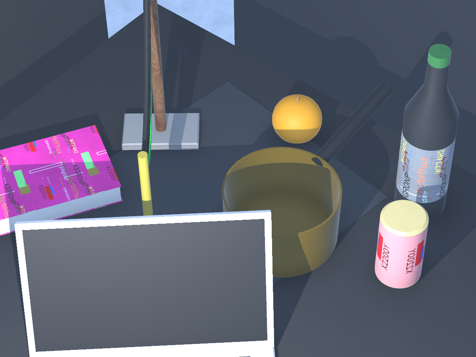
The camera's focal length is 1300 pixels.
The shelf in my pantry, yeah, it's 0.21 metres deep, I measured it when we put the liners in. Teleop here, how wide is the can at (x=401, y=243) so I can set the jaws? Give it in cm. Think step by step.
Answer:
Depth: about 178.4 cm
Endpoints: (377, 241), (424, 247)
Size in pixels = sqrt((424 - 377)^2 + (247 - 241)^2) = 47 px
True size = depth * size in pixels / focal length = 178.4 * 47 / 1300 = 6.4 cm
